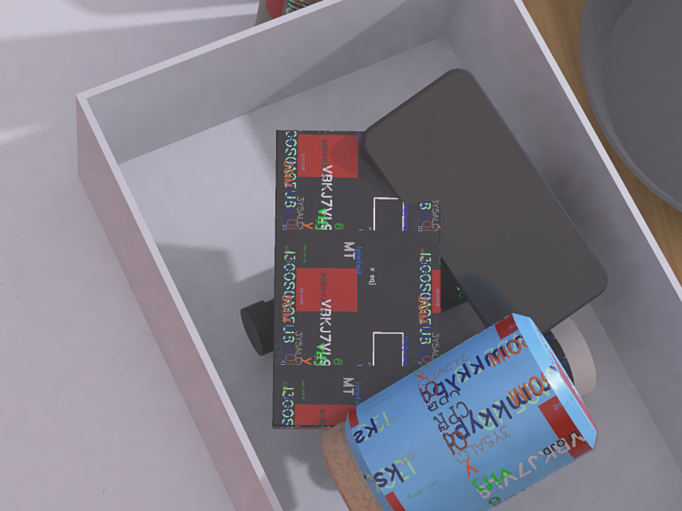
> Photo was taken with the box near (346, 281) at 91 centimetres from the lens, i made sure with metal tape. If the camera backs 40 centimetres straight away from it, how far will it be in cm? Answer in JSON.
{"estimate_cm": 131}
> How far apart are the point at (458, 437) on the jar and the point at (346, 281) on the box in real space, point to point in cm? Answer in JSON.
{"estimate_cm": 13}
